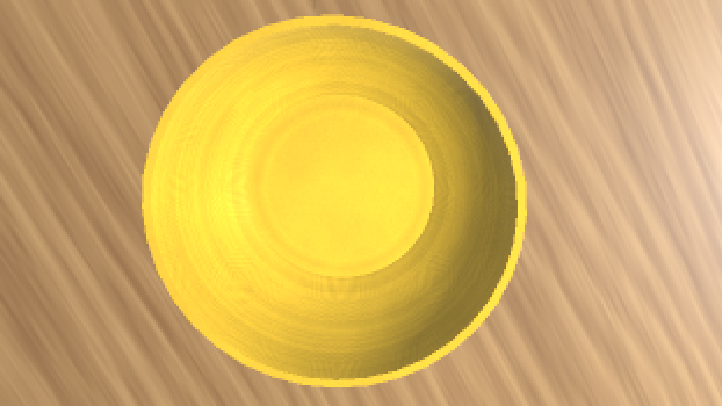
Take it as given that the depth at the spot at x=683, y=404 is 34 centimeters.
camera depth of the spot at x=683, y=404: 34 centimeters
